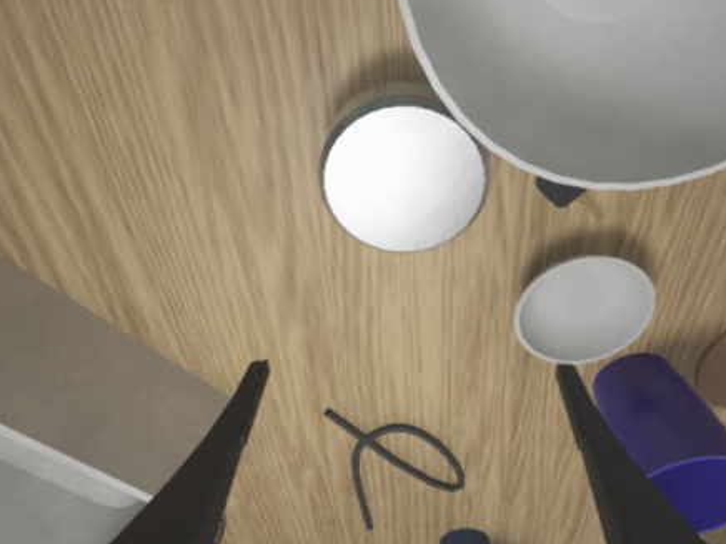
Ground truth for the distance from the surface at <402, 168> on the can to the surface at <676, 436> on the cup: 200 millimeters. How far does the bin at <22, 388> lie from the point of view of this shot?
262 millimeters

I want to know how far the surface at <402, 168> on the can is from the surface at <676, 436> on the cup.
200 millimeters

